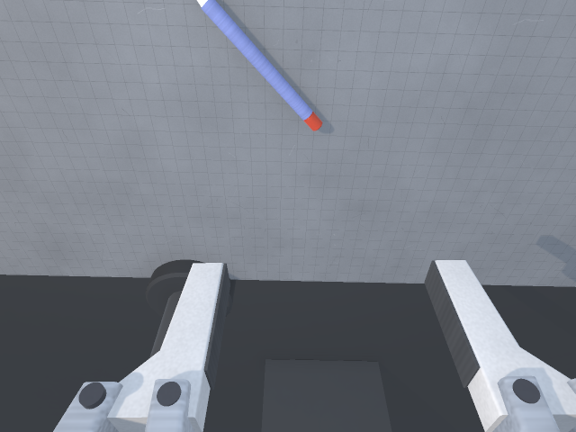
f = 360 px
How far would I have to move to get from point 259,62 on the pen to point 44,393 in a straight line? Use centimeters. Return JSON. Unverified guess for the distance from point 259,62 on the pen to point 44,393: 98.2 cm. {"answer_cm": 256.4}
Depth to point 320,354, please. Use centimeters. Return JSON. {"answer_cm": 175.5}
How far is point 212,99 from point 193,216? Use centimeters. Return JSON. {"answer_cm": 11.3}
